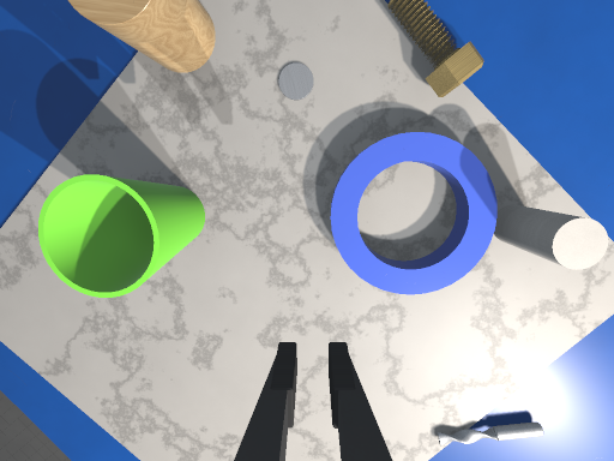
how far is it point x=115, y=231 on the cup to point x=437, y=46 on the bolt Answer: Approximately 0.245 m
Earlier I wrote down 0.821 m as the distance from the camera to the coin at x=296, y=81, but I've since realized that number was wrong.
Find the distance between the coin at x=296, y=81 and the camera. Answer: Approximately 0.25 m
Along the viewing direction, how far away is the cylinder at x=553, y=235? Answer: Approximately 0.19 m
